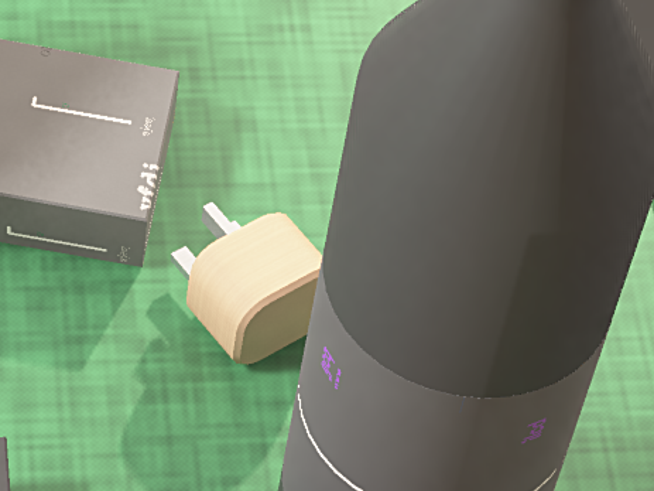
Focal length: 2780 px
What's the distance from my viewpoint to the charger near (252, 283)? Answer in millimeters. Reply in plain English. 960 millimetres or so.
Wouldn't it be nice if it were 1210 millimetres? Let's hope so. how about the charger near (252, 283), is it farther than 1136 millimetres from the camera no
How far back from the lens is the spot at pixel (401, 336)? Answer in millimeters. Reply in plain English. The camera is 786 millimetres from the spot at pixel (401, 336).
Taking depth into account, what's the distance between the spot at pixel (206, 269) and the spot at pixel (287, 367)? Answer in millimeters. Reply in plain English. They're about 49 millimetres apart.
